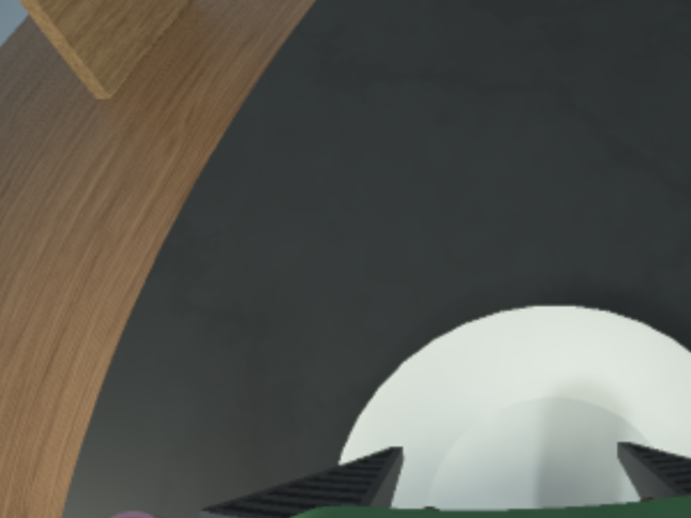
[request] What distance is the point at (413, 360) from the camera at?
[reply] It's 10 in away.
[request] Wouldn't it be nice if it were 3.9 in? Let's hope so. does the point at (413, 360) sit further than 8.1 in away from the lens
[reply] Yes
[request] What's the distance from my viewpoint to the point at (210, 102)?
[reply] 66.4 in.
